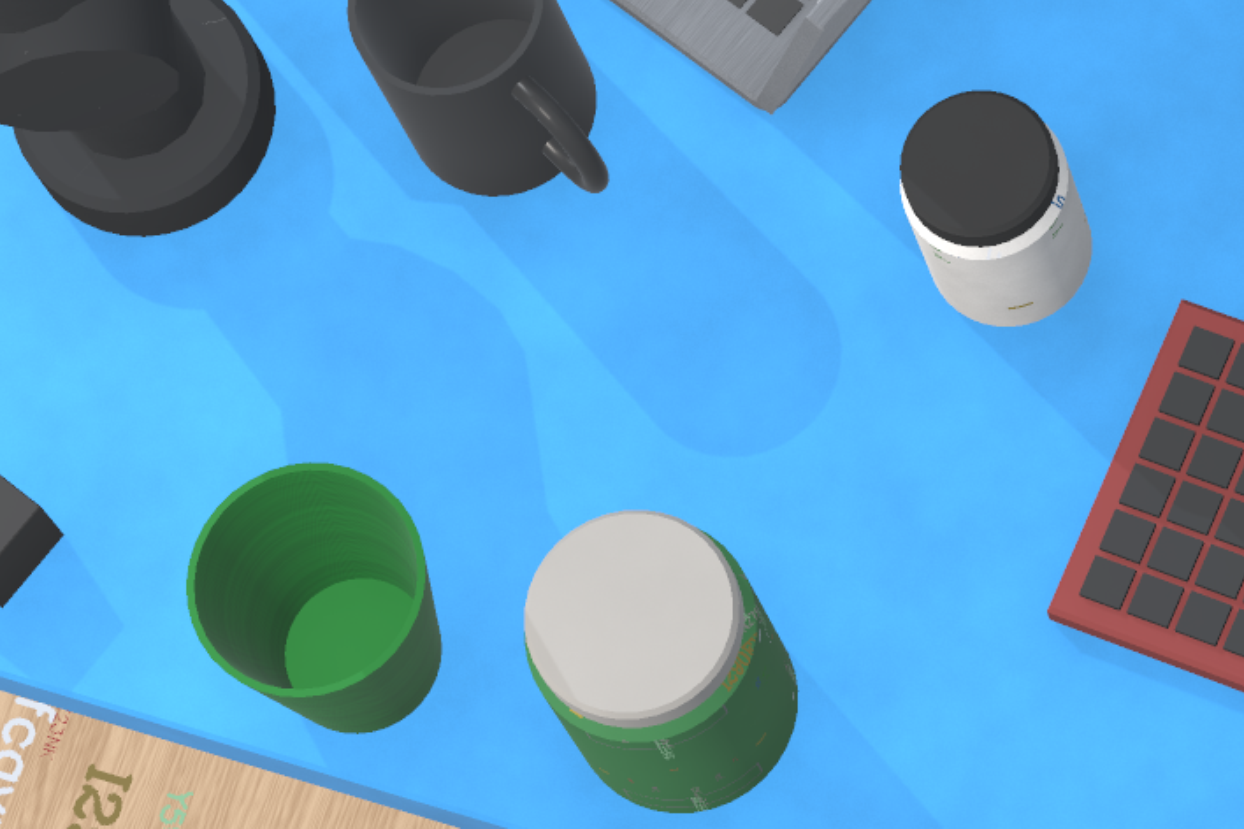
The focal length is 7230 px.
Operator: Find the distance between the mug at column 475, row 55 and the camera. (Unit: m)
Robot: 2.79 m
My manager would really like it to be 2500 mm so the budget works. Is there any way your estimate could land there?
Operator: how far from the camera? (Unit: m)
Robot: 2.79 m
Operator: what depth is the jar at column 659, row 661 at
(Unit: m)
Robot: 2.56 m
